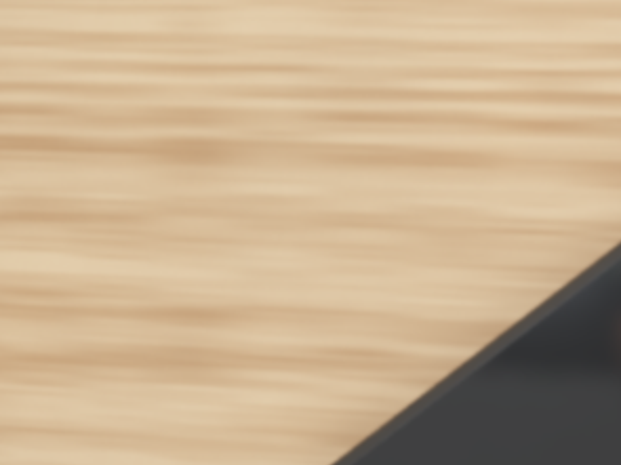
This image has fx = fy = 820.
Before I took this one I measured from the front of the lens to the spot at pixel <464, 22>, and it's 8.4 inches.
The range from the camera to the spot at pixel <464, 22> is 8.4 inches.
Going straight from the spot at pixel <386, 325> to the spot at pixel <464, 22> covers 3.3 inches.
